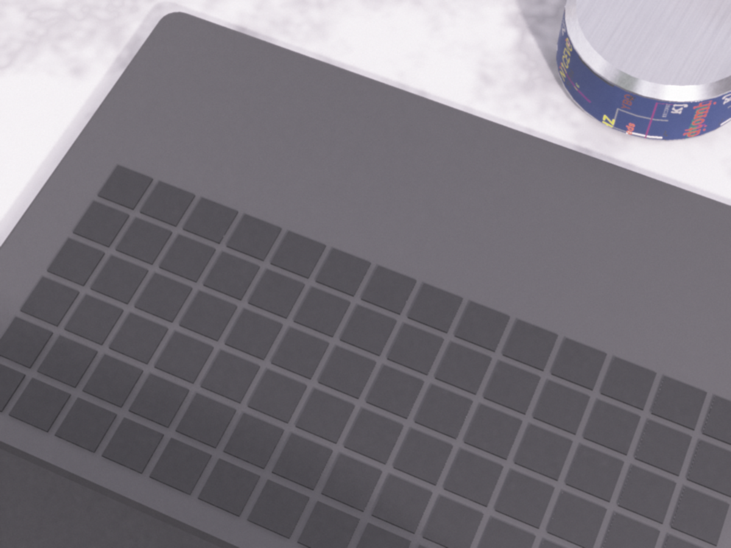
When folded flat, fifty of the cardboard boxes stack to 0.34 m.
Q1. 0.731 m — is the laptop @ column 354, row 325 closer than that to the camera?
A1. yep

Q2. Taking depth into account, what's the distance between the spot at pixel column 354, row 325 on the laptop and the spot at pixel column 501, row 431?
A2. approximately 0.067 m

